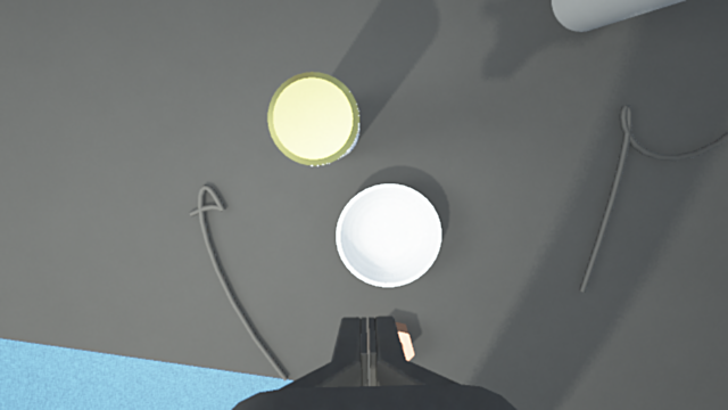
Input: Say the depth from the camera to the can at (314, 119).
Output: 211 millimetres from the camera.
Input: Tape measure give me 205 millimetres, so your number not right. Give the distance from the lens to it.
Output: 205 millimetres, as you mentioned.
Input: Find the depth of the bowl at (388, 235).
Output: The camera is 345 millimetres from the bowl at (388, 235).
